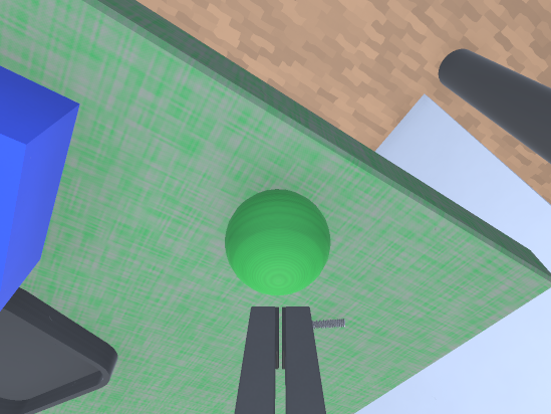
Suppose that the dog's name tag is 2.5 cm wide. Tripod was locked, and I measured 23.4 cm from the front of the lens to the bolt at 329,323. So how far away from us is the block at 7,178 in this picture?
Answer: ~12.7 cm.
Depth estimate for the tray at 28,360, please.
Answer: ~26 cm.
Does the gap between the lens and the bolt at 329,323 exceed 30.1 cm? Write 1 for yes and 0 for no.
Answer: 0
